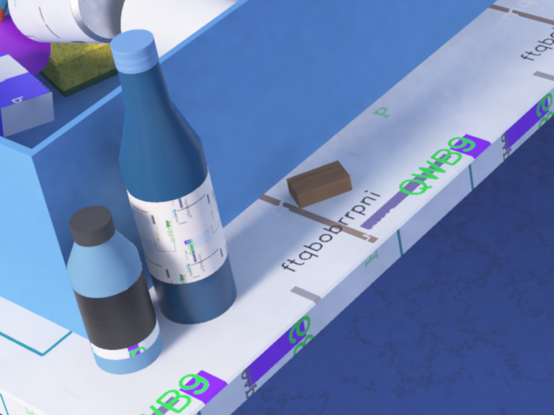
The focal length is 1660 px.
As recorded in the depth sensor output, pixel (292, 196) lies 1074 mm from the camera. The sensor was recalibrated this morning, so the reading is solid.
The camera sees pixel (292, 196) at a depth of 1074 mm.
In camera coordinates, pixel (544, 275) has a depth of 2049 mm.
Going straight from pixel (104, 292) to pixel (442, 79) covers 339 mm.
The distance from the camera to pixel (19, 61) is 1159 mm.
